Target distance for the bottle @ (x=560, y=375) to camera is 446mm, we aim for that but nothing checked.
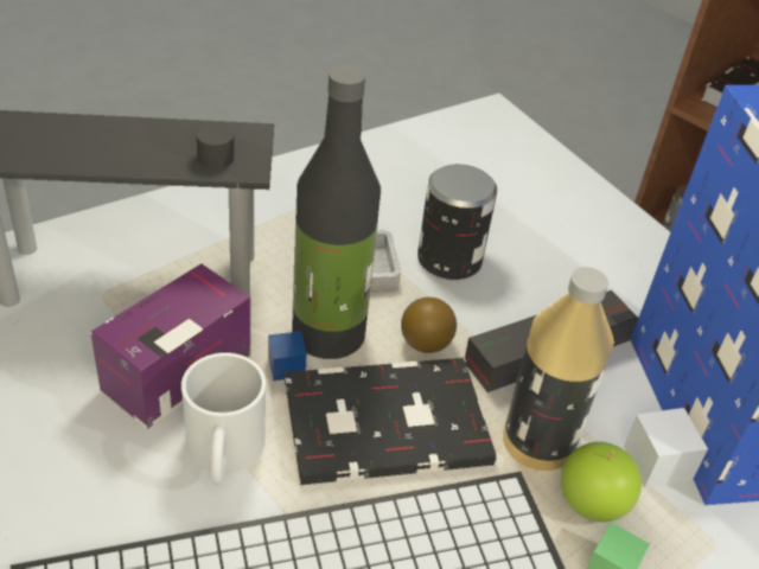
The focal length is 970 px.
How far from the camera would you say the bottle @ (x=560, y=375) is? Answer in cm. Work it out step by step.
Real size ~ 6.7 cm
Endpoints: (523, 357), (600, 378)
Size in pixels = sqrt((600 - 523)**2 + (378 - 357)**2) = 80 px
Distance from the camera = focal length * real size / size in pixels = 970 * 6.7 / 80 = 81.2 cm
